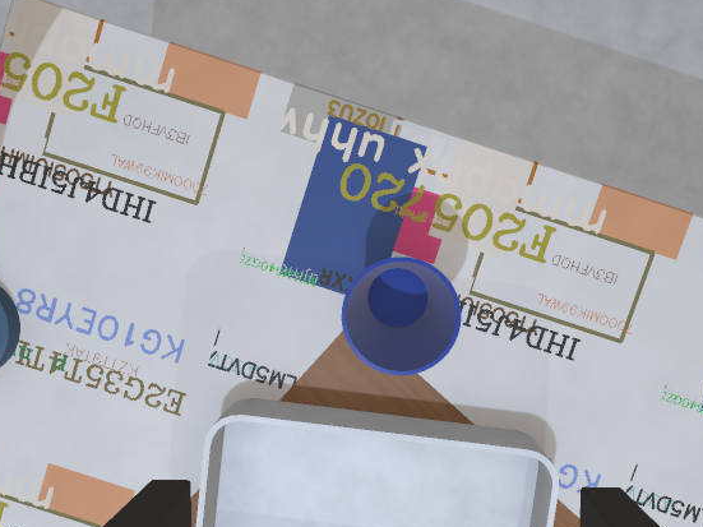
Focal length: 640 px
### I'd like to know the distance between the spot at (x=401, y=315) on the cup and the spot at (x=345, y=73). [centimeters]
94.4 cm

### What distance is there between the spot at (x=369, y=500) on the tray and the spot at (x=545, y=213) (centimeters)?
29 cm

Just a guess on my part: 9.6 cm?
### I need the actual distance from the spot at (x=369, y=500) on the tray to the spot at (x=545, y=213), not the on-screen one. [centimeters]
29 cm

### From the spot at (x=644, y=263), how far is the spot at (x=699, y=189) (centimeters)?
96.7 cm

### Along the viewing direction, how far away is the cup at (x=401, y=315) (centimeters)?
53.8 cm

